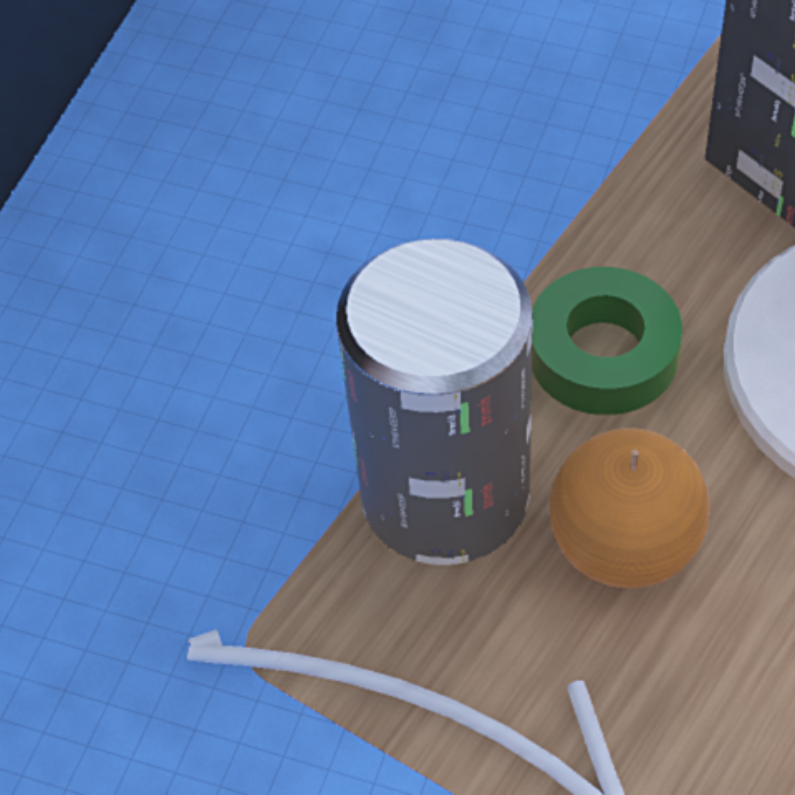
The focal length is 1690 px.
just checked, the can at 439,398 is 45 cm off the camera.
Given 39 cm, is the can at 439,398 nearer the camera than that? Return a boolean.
False
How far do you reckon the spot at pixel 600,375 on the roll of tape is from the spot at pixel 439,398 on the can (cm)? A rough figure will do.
Approximately 11 cm
